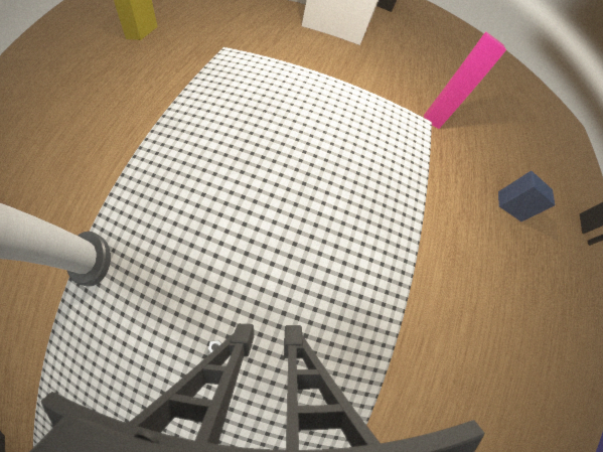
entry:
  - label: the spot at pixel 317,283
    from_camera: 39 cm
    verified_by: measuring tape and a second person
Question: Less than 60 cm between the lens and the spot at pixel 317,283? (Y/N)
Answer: Y.

